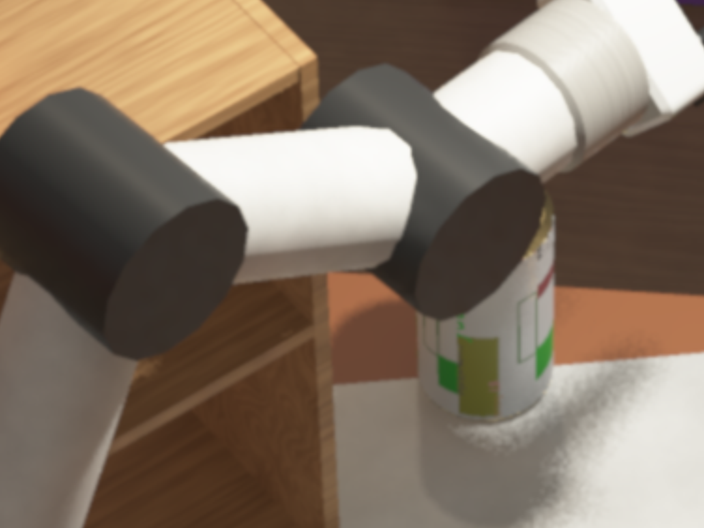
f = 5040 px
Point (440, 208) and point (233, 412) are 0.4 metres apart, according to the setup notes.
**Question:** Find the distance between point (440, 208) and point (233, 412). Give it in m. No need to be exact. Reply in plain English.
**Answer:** Going straight from point (440, 208) to point (233, 412) covers 0.4 metres.

